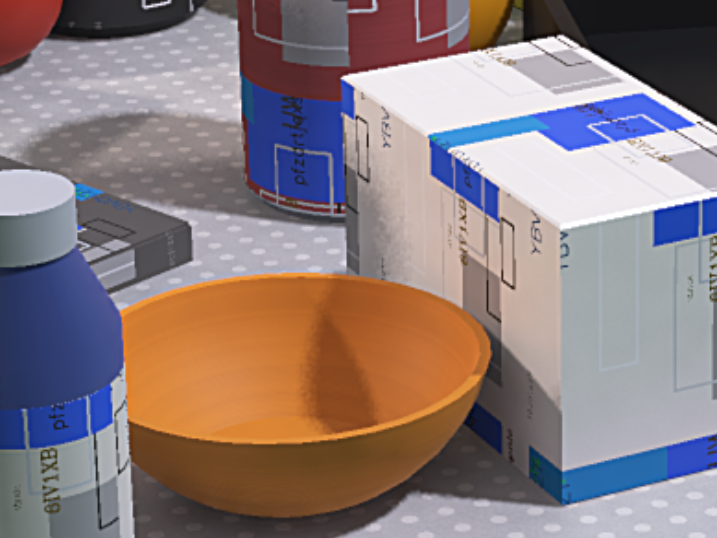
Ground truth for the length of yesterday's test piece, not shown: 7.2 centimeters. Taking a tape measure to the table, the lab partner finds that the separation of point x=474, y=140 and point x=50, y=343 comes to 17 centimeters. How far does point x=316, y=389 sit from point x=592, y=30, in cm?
33

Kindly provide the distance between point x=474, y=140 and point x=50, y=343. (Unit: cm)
17

